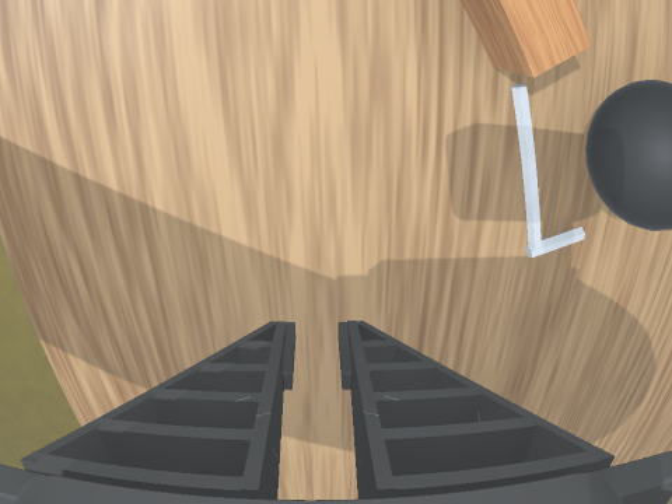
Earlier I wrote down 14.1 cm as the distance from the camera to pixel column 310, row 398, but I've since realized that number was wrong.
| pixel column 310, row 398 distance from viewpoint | 24.9 cm. |
